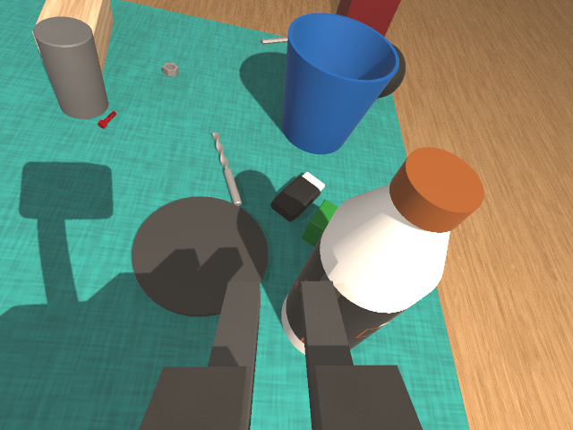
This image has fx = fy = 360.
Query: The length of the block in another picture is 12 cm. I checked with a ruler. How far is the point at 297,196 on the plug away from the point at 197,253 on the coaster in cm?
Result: 9
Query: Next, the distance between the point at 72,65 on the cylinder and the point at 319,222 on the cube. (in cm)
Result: 21
